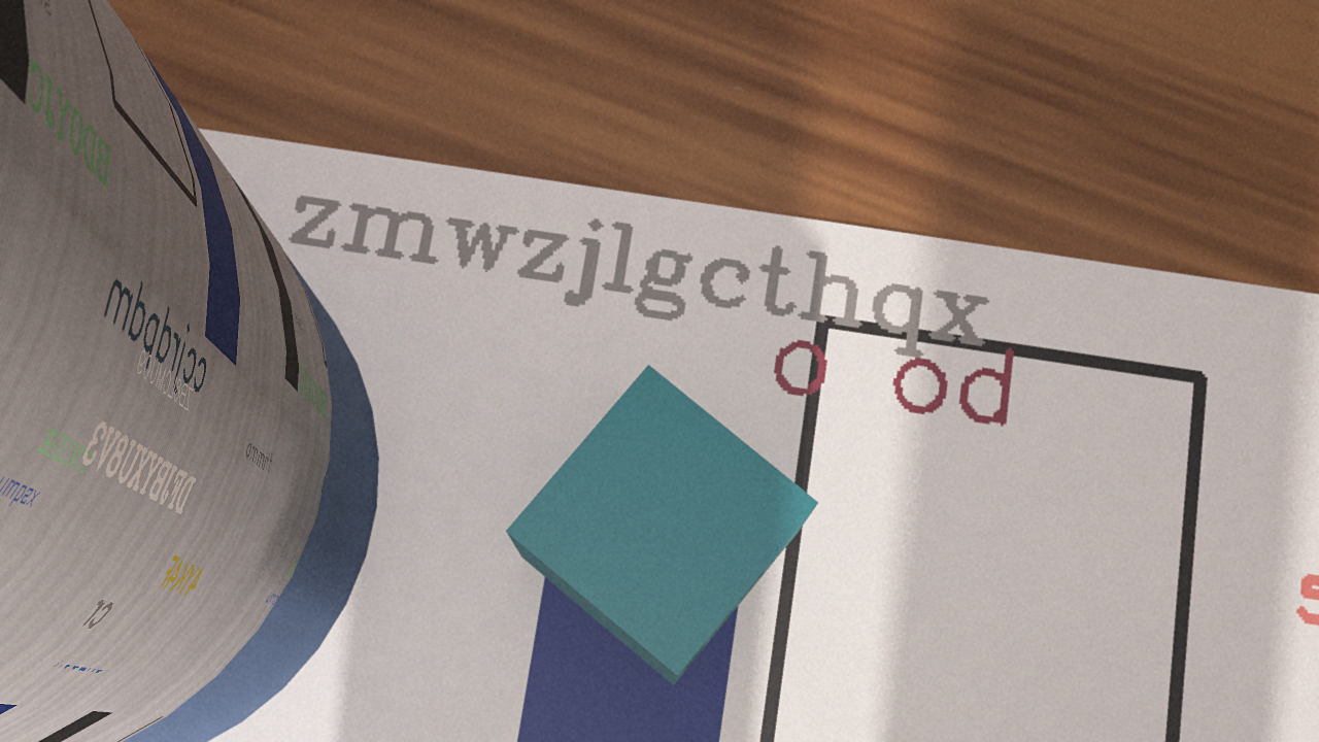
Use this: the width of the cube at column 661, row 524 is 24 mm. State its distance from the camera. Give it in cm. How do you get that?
Actual span = 2.4 cm (as stated)
Opposite edges: (574, 450), (746, 594)
Span in pixels = √((746 − 574)² + (594 − 450)²) = 224 px
Focal length ≈ 1640 px
Depth = focal length × actual span / span in pixels = 1640 × 2.4 / 224 = 17.6 cm
